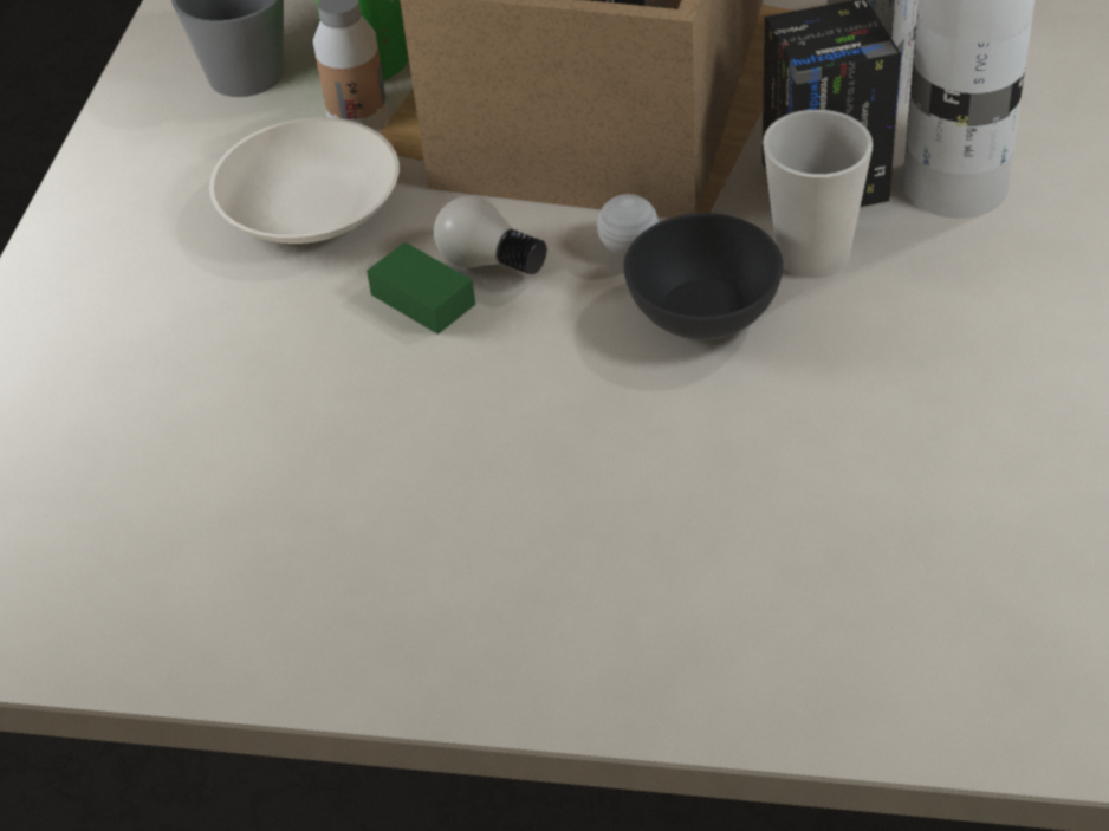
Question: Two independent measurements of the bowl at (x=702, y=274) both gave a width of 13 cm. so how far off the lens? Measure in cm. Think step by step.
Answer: Physical size = 13.0 cm (from the question)
Edges: (624, 276), (780, 276)
Apparent size = 780 - 624 = 156 px
Focal length ≈ 1850 px
Distance from the camera = focal length × physical size / apparent size = 1850 × 13.0 / 156 = 154.2 cm
